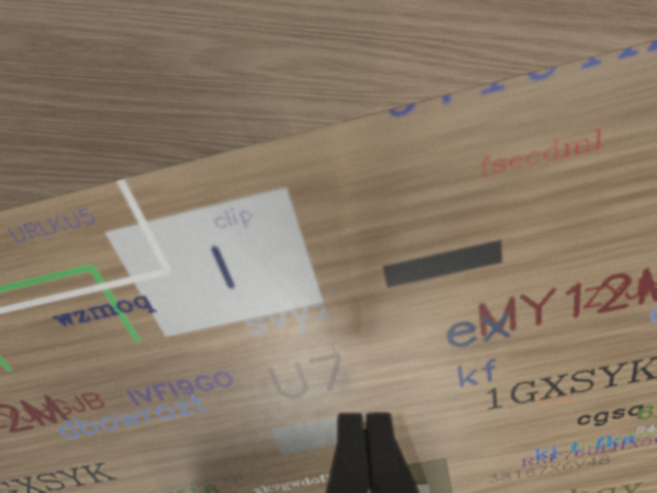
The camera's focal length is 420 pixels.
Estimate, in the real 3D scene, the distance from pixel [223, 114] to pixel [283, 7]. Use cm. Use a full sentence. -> A string stretched from pixel [223, 114] to pixel [283, 7] would measure 26.8 cm.
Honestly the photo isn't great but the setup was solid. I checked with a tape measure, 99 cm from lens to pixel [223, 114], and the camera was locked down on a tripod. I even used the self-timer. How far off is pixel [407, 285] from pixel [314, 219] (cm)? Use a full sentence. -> The distance from pixel [314, 219] to pixel [407, 285] is 3 cm.
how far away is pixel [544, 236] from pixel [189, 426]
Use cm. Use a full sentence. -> From pixel [189, 426] to pixel [544, 236] it is 11.8 cm.
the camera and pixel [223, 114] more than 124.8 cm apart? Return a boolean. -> False
